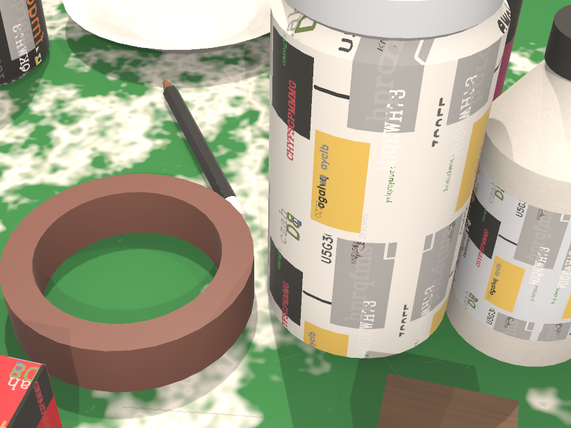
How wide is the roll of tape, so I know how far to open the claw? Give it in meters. Approximately 0.098 m
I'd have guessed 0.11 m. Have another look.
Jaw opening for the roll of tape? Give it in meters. Approximately 0.098 m
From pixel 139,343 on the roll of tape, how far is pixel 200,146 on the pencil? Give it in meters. Approximately 0.141 m
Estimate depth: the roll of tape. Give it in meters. Approximately 0.3 m
